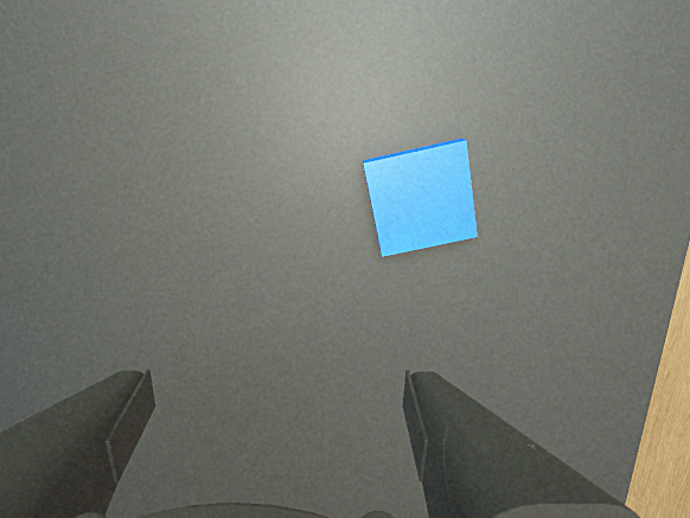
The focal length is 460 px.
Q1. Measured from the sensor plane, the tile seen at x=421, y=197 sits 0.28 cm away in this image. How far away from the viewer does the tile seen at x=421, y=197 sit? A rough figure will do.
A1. It looks closer to 0.28 meters, so I'd double-check that 0.28 cm.

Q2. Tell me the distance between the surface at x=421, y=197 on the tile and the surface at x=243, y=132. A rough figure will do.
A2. 0.11 meters

